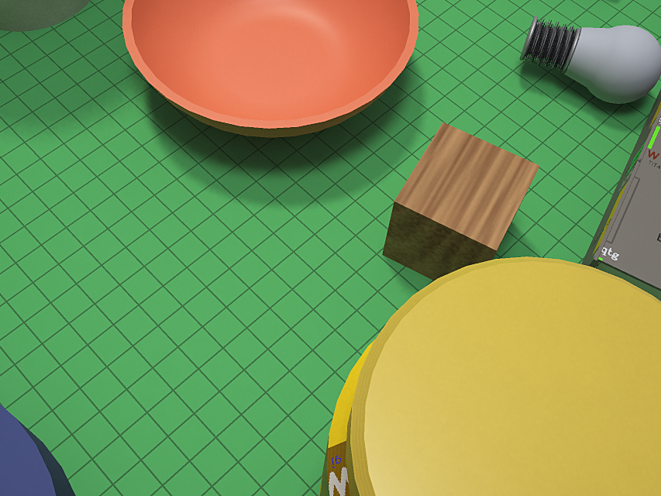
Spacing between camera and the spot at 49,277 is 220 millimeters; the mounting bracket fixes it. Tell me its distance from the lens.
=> 220 millimeters
